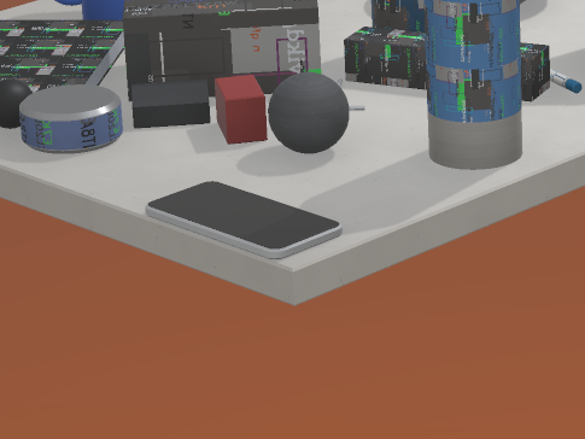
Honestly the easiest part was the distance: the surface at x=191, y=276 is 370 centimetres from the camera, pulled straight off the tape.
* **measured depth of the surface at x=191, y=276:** 370 centimetres.
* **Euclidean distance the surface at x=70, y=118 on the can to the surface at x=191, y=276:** 188 centimetres.
